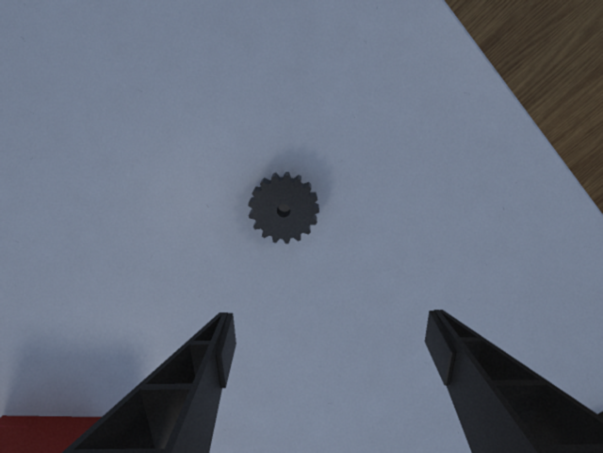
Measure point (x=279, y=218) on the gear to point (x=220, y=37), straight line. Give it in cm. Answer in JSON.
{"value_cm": 12.1}
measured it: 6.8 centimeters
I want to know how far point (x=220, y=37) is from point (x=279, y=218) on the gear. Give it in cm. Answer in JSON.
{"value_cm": 6.8}
